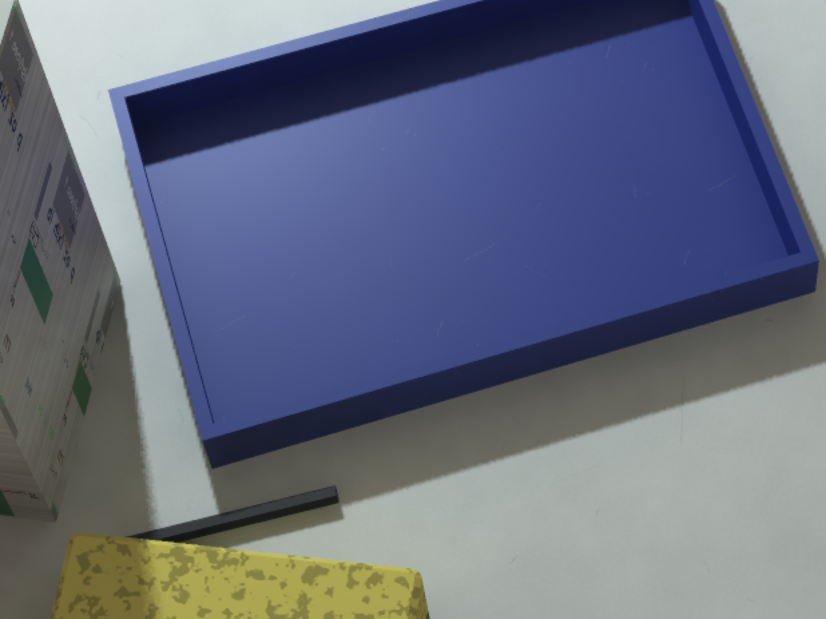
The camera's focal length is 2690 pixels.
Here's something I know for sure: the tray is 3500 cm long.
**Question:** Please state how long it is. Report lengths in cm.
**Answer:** 3500 cm can't be right. It looks like about 20.4 cm.

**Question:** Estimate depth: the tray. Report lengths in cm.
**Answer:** 90.3 cm.

